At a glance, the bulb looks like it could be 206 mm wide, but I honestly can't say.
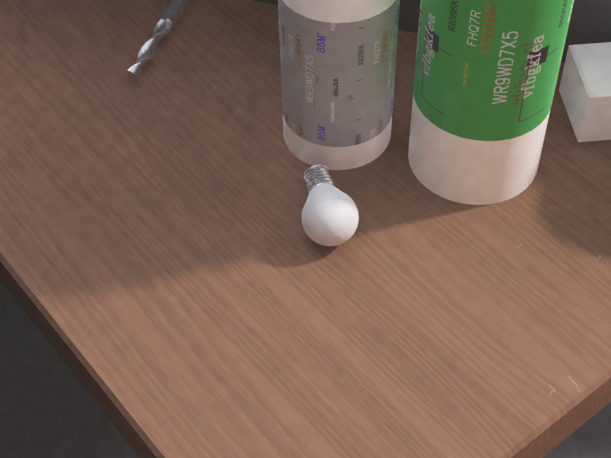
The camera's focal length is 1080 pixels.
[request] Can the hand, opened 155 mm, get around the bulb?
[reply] Yes.
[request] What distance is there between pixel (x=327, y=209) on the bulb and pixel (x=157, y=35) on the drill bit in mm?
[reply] 158 mm.
